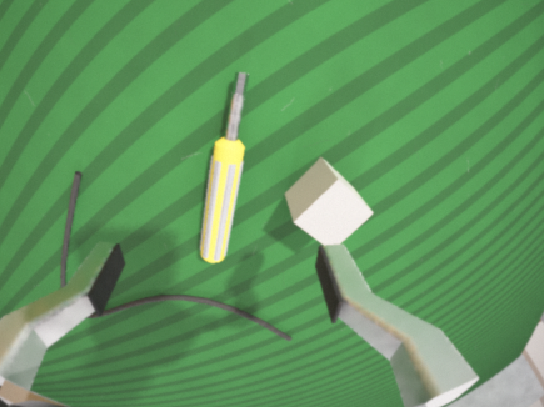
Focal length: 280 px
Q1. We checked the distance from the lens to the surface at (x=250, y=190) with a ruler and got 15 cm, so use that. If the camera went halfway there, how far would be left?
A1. 7.5 cm

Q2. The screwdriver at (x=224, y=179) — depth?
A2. 12.9 cm

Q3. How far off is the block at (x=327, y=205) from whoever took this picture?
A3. 12.6 cm

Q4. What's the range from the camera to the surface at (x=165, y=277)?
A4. 17.7 cm

